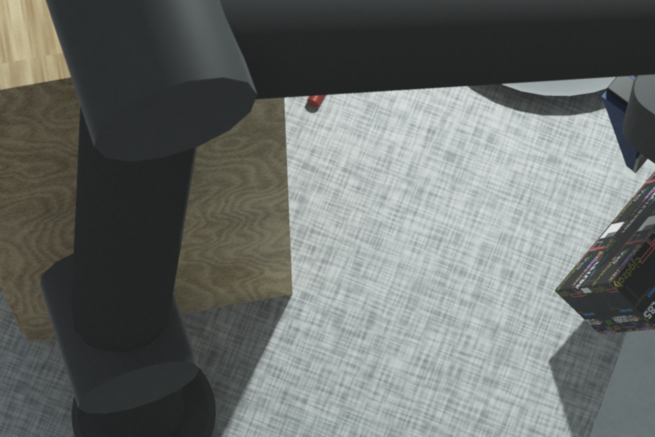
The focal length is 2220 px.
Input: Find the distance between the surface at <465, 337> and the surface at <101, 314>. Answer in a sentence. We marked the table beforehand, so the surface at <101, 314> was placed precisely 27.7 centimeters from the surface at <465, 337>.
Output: A straight line from the surface at <465, 337> to the surface at <101, 314> would be 27.7 centimeters long.
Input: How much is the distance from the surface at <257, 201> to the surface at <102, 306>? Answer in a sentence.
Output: Measured in 3D, the distance from the surface at <257, 201> to the surface at <102, 306> is 13.7 centimeters.
